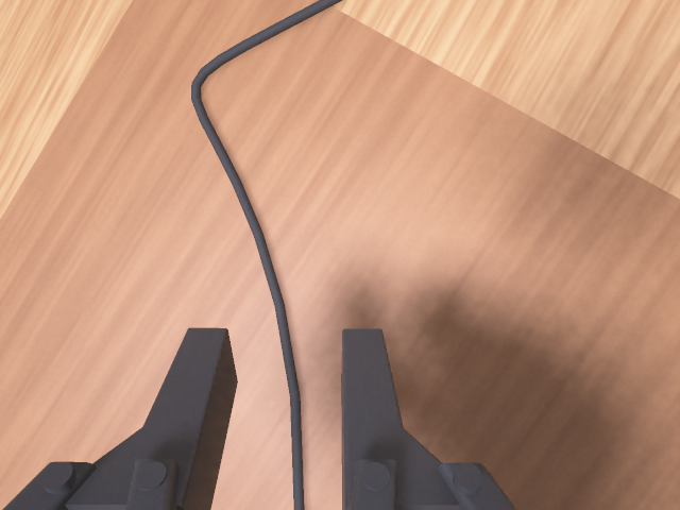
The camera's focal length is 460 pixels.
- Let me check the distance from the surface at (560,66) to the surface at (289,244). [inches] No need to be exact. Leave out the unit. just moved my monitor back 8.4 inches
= 5
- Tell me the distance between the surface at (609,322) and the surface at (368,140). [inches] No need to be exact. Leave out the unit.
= 4
